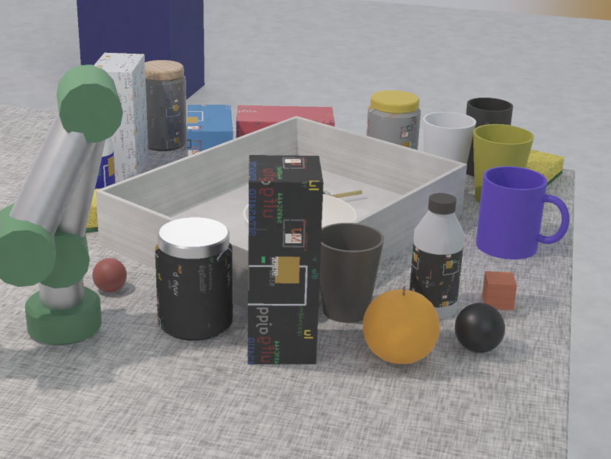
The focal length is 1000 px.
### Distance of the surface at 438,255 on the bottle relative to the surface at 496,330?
~4.3 inches

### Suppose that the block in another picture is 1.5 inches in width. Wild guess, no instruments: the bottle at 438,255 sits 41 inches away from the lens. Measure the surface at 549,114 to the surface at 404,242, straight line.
~114.3 inches

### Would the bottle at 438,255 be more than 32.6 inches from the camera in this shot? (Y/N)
Y

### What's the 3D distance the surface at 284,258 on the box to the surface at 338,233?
~6.4 inches

